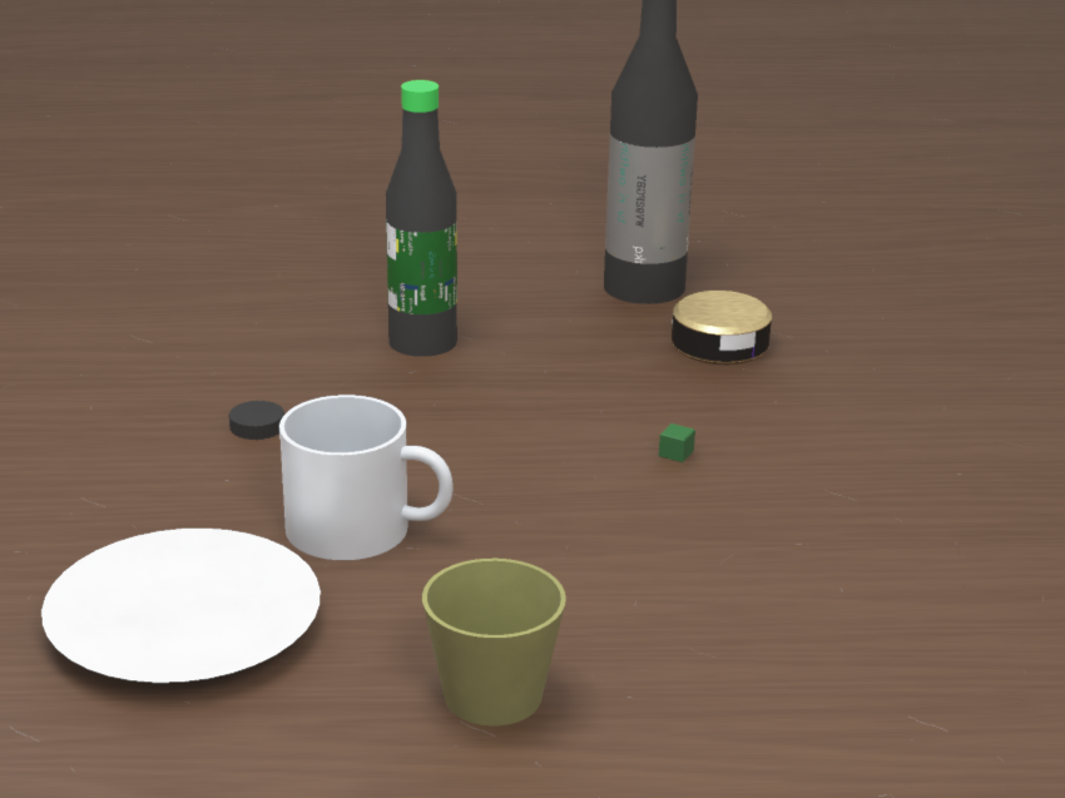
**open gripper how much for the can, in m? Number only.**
0.08

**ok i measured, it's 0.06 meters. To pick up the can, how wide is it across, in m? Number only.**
0.06

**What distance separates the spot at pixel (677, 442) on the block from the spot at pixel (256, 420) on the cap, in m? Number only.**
0.24

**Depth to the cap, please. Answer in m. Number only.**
1.08

